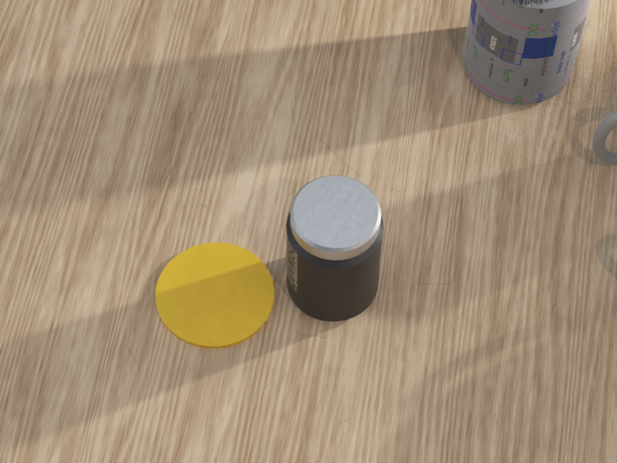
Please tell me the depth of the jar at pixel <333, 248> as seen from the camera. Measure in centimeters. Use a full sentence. Seen from the camera, the jar at pixel <333, 248> lies at a depth of 106.4 cm.
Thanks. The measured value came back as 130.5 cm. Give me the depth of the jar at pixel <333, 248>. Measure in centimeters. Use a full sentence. The depth of the jar at pixel <333, 248> is 130.5 cm.
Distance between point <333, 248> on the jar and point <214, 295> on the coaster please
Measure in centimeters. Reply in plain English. Straight-line distance, point <333, 248> on the jar to point <214, 295> on the coaster: 16.2 cm.
